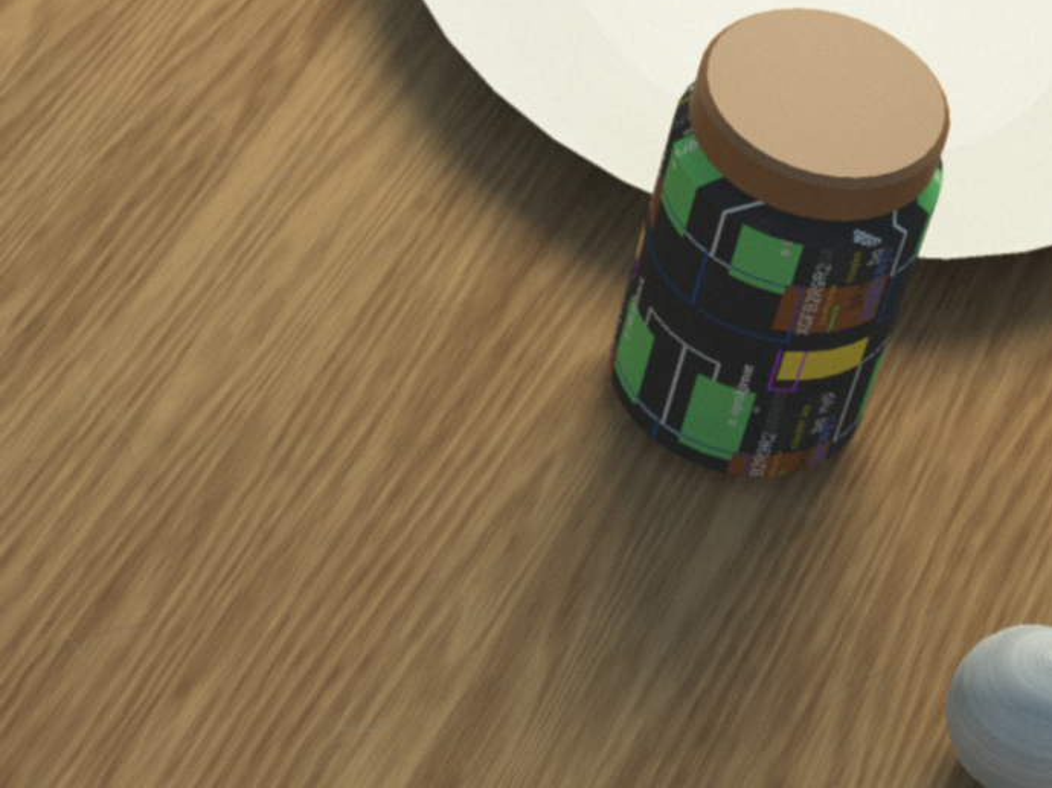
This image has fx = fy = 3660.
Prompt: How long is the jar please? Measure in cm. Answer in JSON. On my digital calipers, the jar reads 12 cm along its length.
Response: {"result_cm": 12}

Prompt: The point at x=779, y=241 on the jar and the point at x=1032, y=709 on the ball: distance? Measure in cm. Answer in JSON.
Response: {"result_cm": 12.4}

